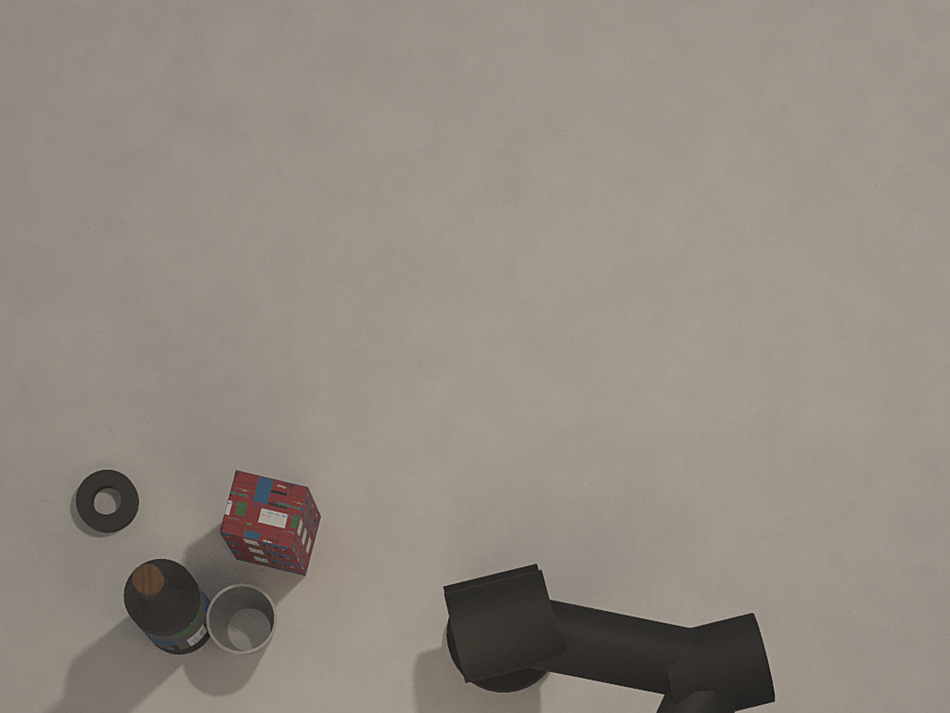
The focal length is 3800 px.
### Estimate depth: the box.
about 3.94 meters

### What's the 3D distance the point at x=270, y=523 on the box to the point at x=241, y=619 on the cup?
about 0.2 meters

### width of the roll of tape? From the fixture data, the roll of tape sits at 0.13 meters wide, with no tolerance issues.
0.13 meters

